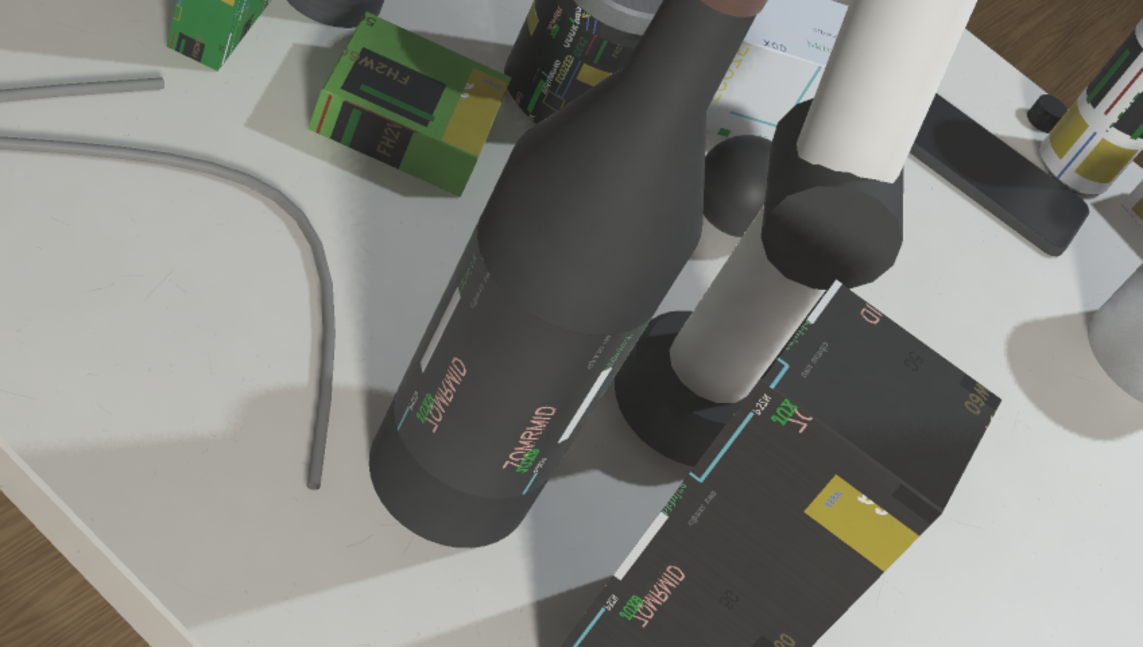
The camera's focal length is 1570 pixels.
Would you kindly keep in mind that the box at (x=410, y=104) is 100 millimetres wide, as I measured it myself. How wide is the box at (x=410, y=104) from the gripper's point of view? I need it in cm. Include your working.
Physical span = 10.0 cm (given)
So the width is 10.0 cm.
